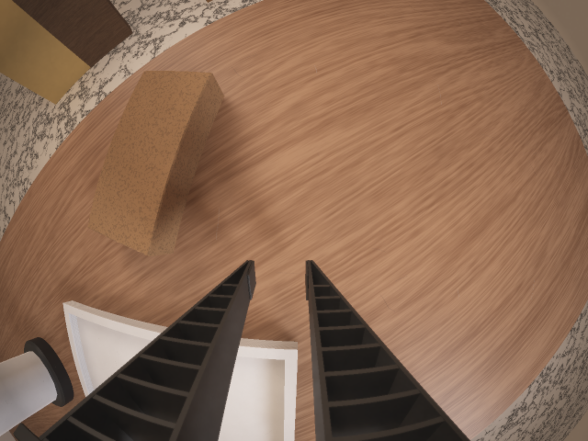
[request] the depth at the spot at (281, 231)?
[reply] 15.4cm
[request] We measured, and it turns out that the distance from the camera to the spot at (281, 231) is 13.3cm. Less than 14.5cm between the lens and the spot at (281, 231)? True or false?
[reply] true
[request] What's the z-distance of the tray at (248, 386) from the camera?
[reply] 12.5cm
